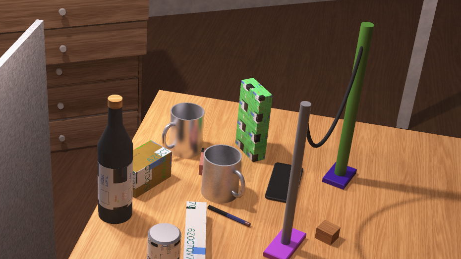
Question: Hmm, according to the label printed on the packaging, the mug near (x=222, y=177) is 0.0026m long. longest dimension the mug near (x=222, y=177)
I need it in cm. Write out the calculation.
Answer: 0.0026m can't be right, so I'll go by the picture.
Distance from the camera ≈ 187.4 cm
Edges: (223, 144), (223, 203)
Size in pixels = 203 − 144 = 59 px
Focal length ≈ 810 px
Actual size = distance from the camera × size in pixels / focal length = 187.4 × 59 / 810 = 13.7 cm
